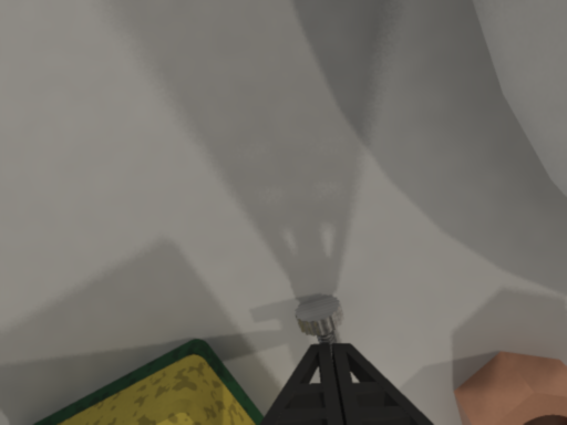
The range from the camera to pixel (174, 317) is 12 cm.
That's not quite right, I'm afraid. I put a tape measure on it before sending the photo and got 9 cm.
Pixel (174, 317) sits 9 cm from the camera.
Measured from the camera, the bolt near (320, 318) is 8 cm away.
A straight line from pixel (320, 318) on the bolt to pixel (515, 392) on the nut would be 4 cm long.
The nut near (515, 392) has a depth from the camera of 9 cm.
